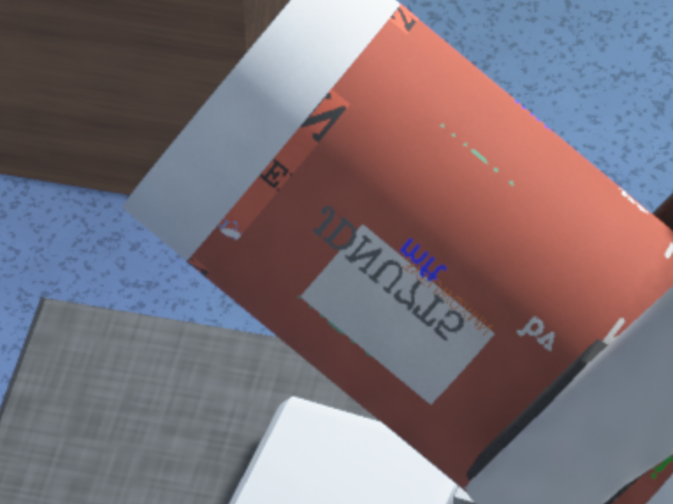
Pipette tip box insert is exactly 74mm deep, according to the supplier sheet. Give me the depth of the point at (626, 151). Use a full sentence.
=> The point at (626, 151) sits 2205mm from the camera.
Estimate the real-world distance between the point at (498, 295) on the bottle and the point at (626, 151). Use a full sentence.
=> The vector from the point at (498, 295) on the bottle to the point at (626, 151) has a length of 1521mm.
